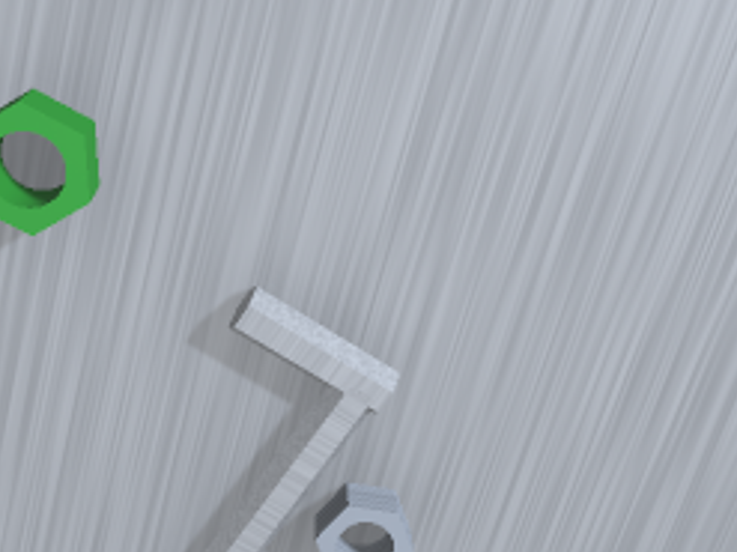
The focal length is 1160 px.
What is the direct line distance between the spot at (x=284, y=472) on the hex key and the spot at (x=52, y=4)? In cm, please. Roughly 9 cm
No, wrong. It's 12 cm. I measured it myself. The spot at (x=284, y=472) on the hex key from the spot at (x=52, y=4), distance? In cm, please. 12 cm
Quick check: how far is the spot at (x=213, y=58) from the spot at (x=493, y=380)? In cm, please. Roughly 10 cm
